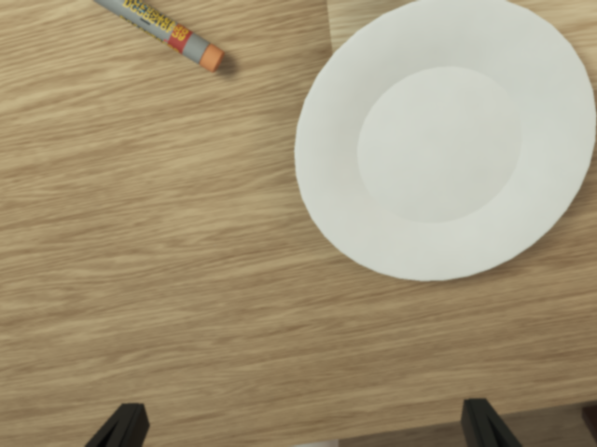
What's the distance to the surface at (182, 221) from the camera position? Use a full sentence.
The camera sees the surface at (182, 221) at a depth of 401 mm.

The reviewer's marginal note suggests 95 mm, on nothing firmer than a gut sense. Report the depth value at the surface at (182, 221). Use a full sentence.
Seen from the camera, the surface at (182, 221) lies at a depth of 401 mm.

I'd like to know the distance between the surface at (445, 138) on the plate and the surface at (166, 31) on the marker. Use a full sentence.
From the surface at (445, 138) on the plate to the surface at (166, 31) on the marker it is 203 mm.

